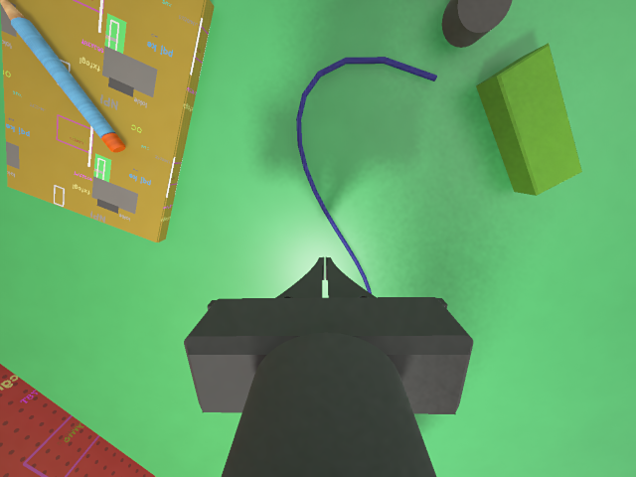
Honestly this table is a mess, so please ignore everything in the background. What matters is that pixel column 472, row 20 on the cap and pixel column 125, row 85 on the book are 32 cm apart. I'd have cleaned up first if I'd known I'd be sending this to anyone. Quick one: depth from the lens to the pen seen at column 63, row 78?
21.1 cm from the camera.

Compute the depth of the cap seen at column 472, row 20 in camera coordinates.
18.9 cm.

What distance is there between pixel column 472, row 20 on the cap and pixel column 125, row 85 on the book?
Straight line: 32 cm.

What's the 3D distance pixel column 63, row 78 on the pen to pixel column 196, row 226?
I get 17.4 cm.

